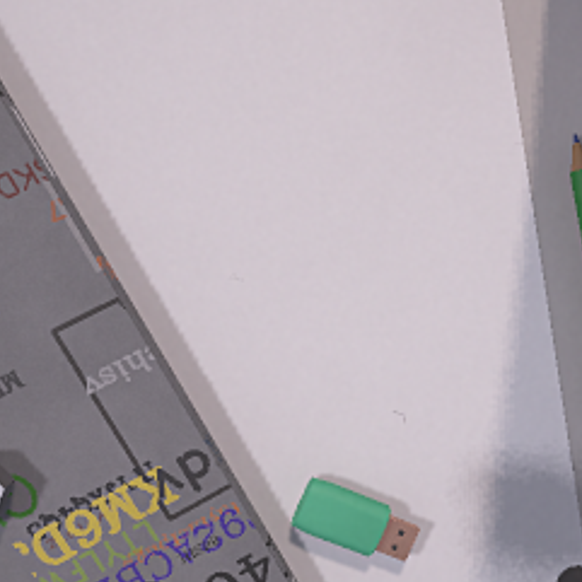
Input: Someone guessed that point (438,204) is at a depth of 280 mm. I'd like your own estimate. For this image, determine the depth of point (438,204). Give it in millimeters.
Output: 246 mm
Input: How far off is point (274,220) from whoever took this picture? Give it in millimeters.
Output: 243 mm
